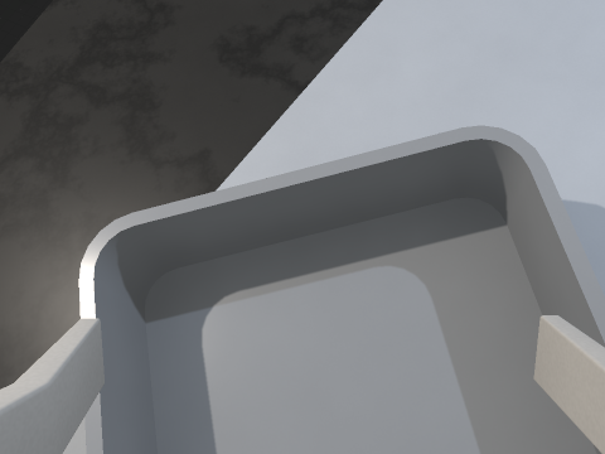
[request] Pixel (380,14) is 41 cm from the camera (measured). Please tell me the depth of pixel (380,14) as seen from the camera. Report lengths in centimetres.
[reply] 41 cm
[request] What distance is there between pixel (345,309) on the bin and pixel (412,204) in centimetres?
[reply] 7.1 cm
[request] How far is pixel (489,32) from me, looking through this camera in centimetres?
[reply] 39 cm
